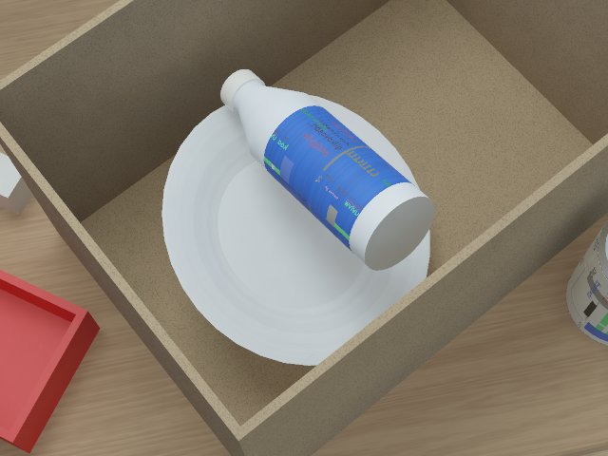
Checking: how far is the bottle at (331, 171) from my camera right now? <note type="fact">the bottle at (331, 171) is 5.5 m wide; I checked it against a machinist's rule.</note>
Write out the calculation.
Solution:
5.5 m can't be right, so I'll go by the picture.
True size: about 5.5 cm
Opposite edges: (293, 195), (350, 130)
Apparent size = sqrt((350 - 293)^2 + (195 - 130)^2) = 86 px
Focal length: about 1070 px
Distance = focal length * true size / apparent size = 1070 * 5.5 / 86 = 68.4 cm
